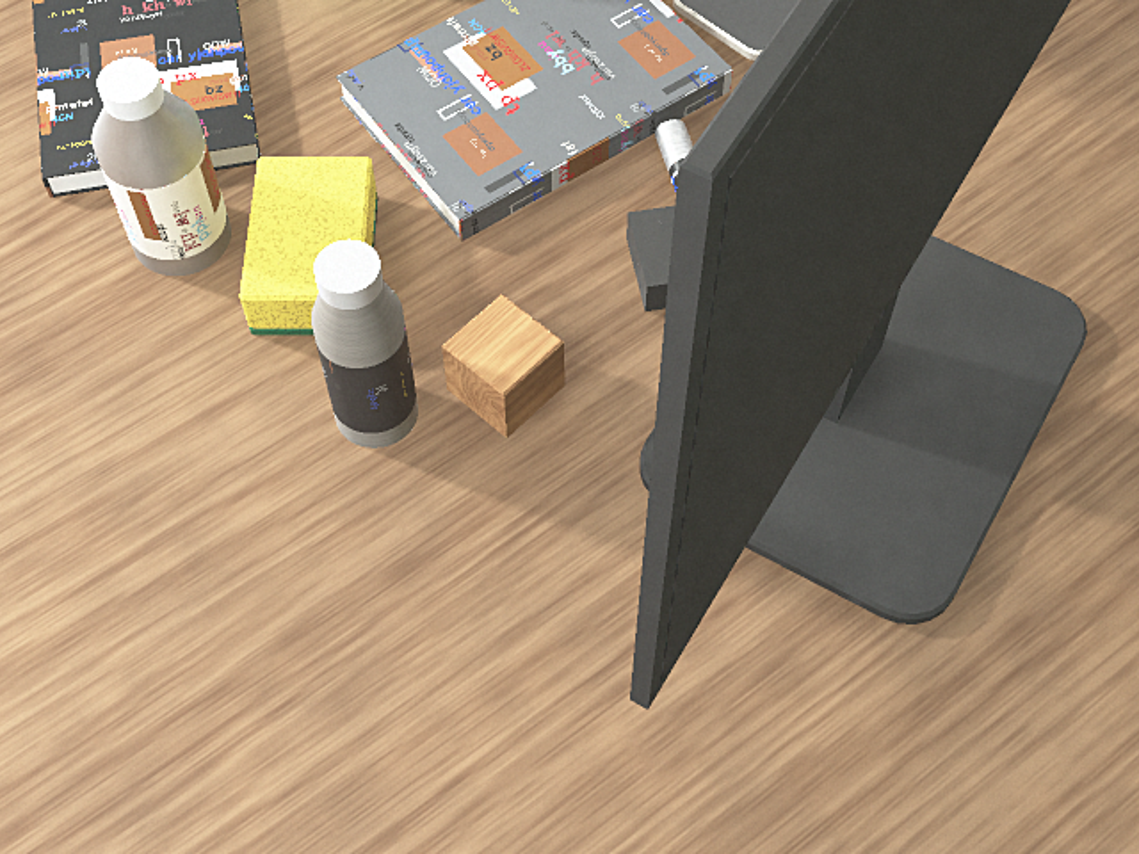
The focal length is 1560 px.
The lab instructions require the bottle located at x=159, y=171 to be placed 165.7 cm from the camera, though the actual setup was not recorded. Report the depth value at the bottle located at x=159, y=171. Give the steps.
Actual size ≈ 5.3 cm
Edge pixels: (107, 183), (207, 149)
Size in the image = sqrt((207 - 107)^2 + (183 - 149)^2) = 106 px
Distance = focal length * actual size / size in the image = 1560 * 5.3 / 106 = 78.0 cm
